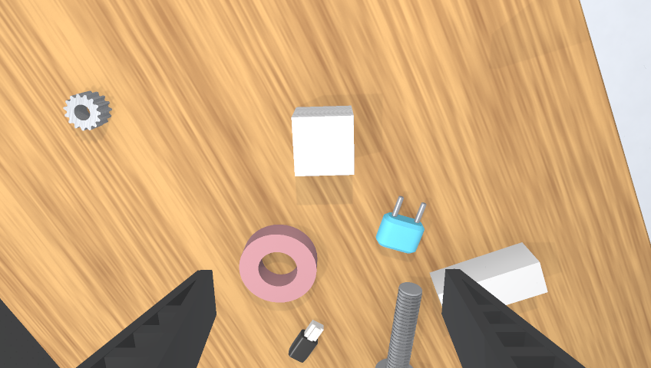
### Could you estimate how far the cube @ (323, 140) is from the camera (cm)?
29.9

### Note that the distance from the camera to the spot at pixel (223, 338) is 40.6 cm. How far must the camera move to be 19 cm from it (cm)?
21.6

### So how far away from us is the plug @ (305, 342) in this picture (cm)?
39

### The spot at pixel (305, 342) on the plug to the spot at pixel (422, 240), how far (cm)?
13.8

